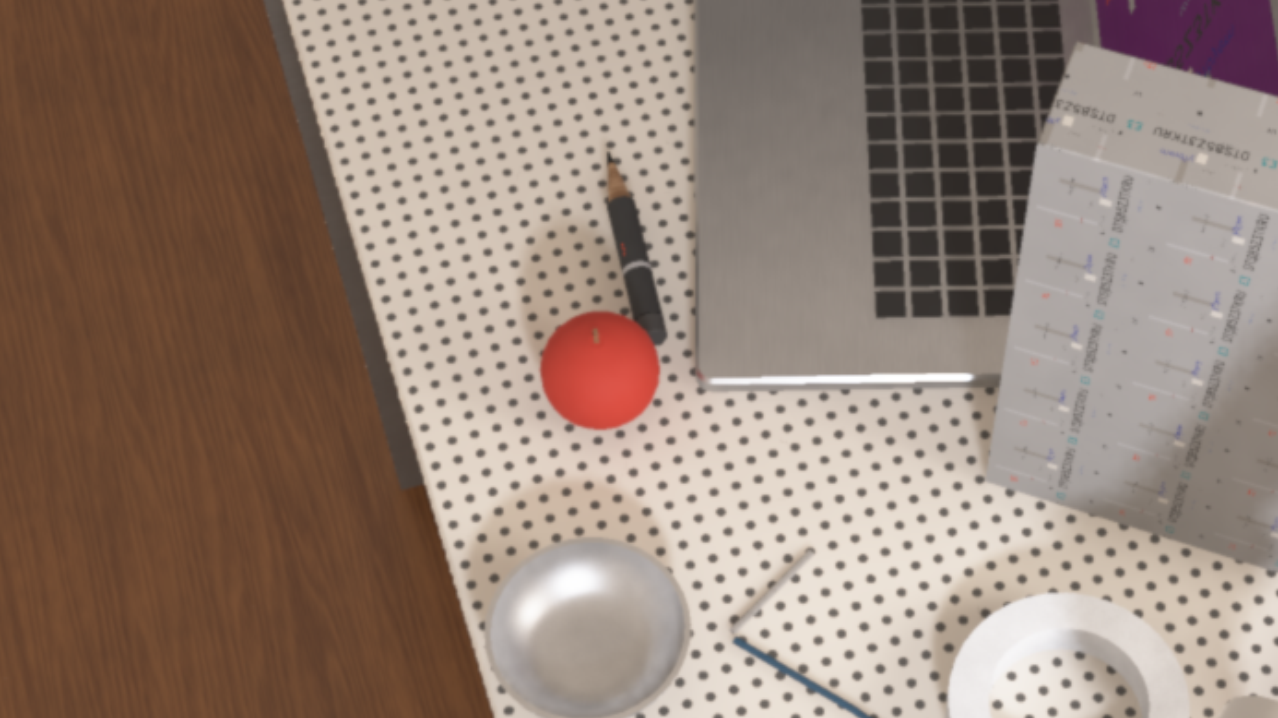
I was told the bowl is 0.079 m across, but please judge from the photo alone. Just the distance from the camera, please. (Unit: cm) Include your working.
Physical span ~ 9.5 cm
Edge pixels: (518, 701), (658, 561)
Span in pixels = sqrt((658 - 518)**2 + (701 - 561)**2) = 198 px
Focal length ~ 2450 px
Distance = focal length * physical span / span in pixels = 2450 * 9.5 / 198 = 117.6 cm
